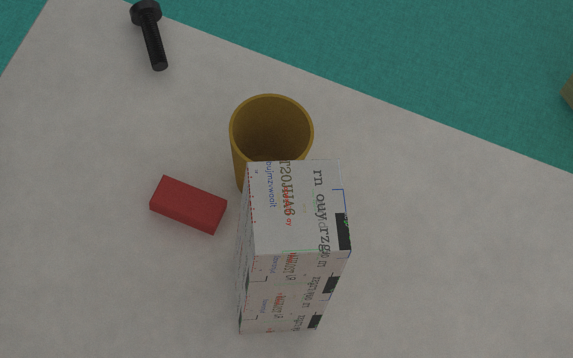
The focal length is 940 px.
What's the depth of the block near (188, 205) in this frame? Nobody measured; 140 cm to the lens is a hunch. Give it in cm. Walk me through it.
Physical size ≈ 6.3 cm
Endpoints: (155, 191), (221, 218)
Size in the image = √((221 - 155)² + (218 - 191)²) = 71 px
Distance = focal length · physical size / size in the image = 940 · 6.3 / 71 = 83.4 cm
